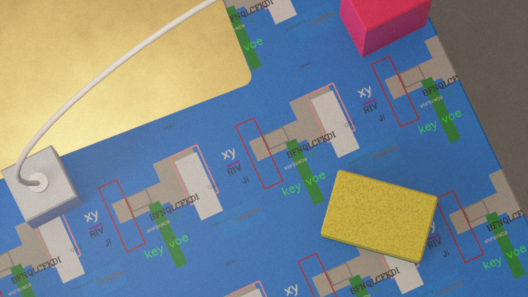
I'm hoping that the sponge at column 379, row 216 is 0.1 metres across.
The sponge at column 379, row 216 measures 0.08 metres across.
